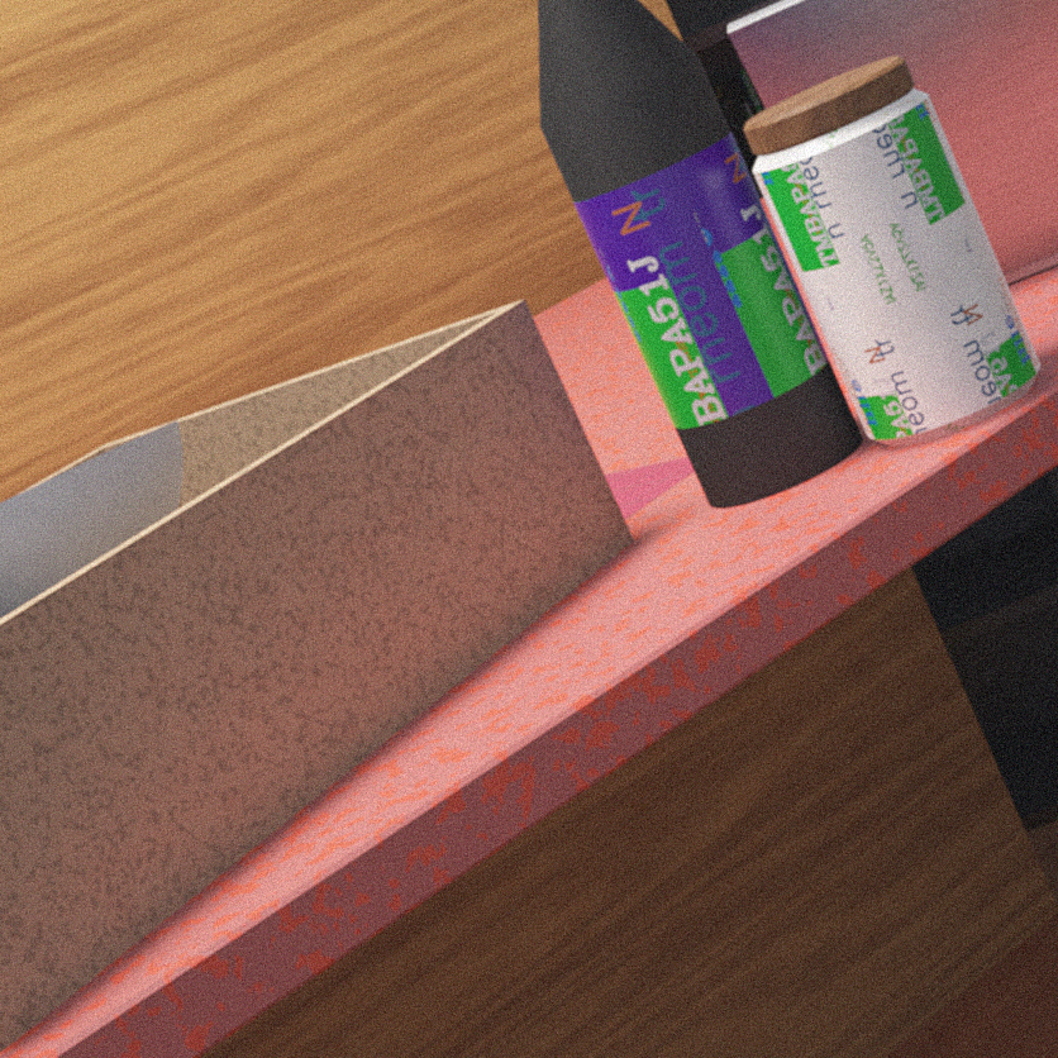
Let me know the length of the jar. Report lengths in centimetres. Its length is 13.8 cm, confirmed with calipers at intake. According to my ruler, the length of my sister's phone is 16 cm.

13.8 cm.

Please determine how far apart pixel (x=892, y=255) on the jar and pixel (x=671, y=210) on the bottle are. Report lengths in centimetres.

8.6 cm.

